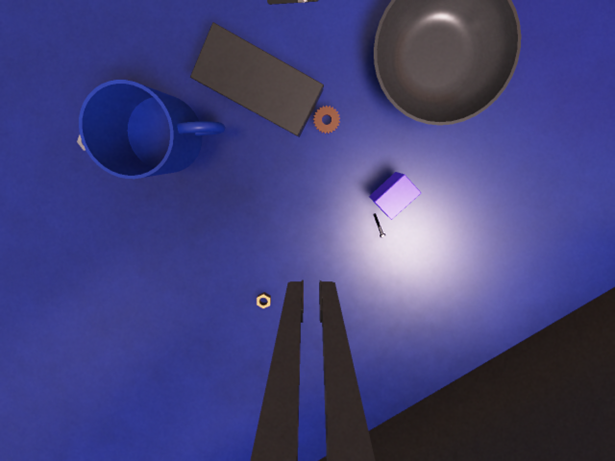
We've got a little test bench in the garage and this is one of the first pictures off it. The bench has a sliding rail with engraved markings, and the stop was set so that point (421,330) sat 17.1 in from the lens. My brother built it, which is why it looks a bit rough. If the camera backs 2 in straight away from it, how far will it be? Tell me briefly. It works out to 19.1 in.
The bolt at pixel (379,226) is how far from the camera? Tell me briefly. It's 15.8 in away.
